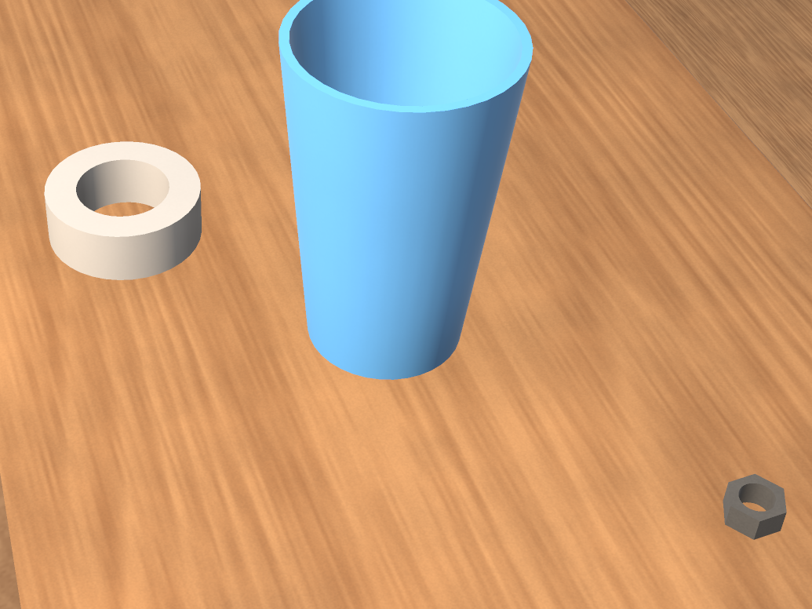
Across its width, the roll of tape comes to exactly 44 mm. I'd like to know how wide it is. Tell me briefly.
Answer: 44 mm wide.
